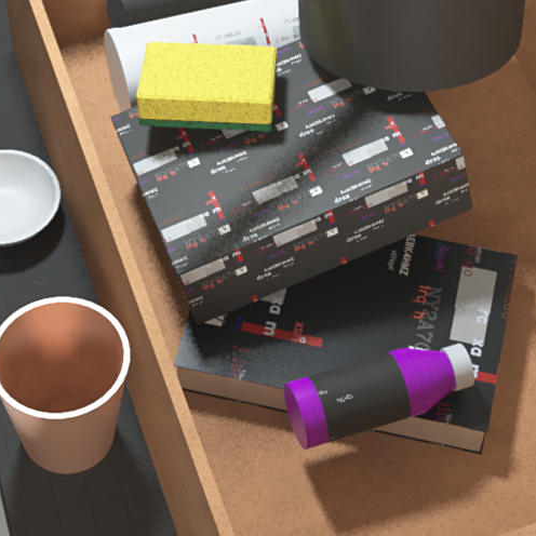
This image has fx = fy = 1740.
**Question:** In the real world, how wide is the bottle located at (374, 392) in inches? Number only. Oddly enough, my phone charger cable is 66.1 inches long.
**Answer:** 1.7

